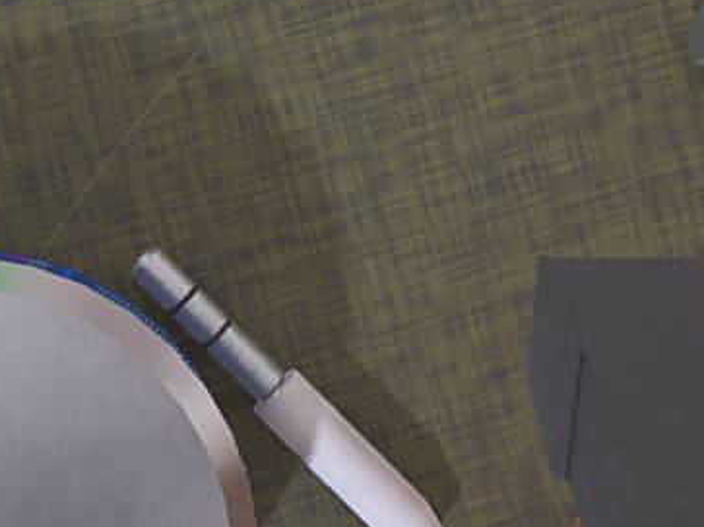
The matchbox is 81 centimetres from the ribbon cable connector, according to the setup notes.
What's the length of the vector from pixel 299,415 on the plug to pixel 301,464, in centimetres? Approximately 1.3 centimetres.
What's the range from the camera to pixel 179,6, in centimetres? The camera is 21.5 centimetres from pixel 179,6.
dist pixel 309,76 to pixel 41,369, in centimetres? Around 6.9 centimetres, point to point.
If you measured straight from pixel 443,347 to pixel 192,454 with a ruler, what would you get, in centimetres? Close to 5.7 centimetres.
